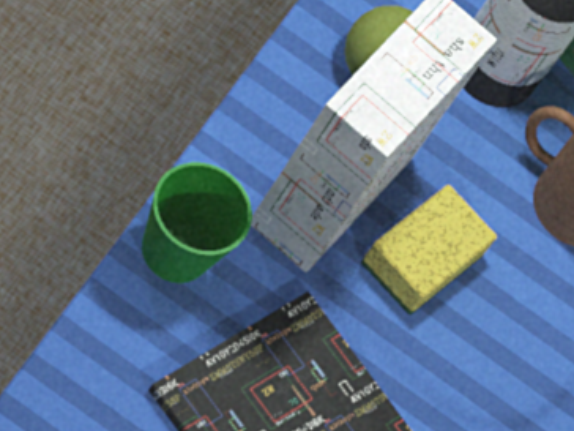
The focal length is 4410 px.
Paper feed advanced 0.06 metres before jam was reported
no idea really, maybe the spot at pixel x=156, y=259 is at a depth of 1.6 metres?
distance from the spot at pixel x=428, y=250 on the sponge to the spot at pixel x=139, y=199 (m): 0.97
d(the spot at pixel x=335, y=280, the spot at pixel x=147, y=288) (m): 0.16
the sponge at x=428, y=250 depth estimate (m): 3.56
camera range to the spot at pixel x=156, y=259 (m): 3.5
